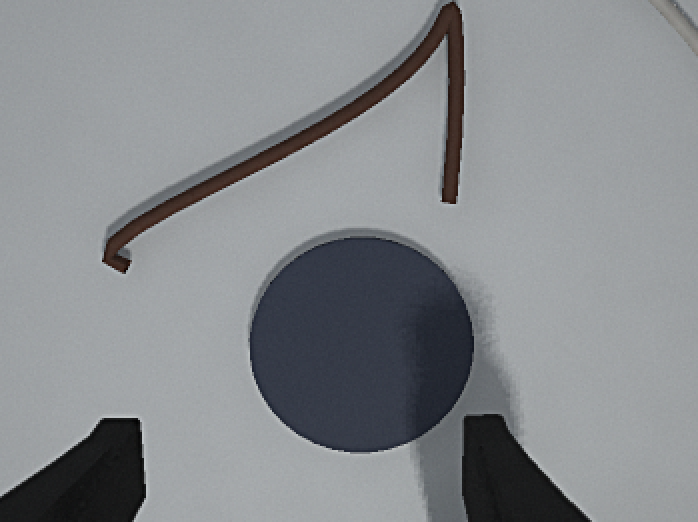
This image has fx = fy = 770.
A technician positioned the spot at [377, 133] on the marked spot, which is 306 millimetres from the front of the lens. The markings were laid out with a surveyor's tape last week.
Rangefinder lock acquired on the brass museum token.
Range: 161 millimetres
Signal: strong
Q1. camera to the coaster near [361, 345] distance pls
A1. ~322 millimetres

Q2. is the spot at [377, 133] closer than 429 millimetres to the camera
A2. yes

